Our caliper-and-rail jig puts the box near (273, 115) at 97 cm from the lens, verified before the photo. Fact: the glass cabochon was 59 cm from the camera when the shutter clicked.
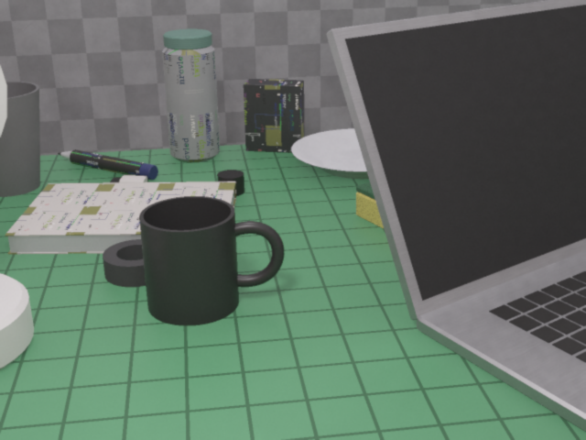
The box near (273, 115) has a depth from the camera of 97 cm.
